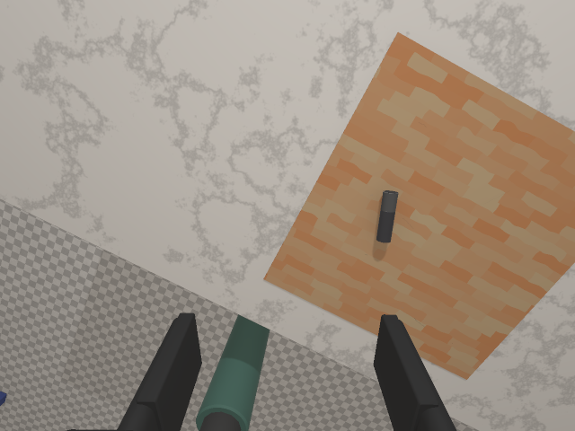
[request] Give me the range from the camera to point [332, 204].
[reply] 0.379 m or so.
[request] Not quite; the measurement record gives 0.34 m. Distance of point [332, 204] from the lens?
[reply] The depth is 0.34 m.
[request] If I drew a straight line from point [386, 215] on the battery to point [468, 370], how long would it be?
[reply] It comes to 0.255 m.
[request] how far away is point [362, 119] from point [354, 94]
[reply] 0.027 m
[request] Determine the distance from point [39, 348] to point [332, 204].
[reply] 1.493 m
